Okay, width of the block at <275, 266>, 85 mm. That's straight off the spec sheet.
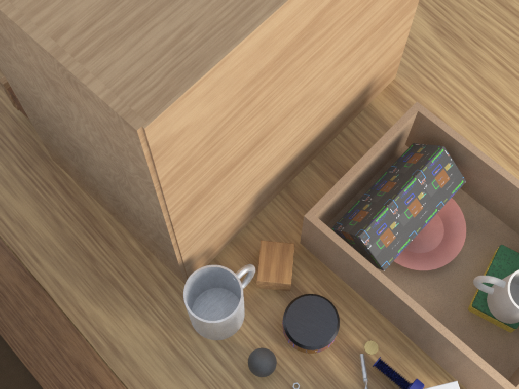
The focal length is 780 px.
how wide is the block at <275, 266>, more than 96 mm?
No
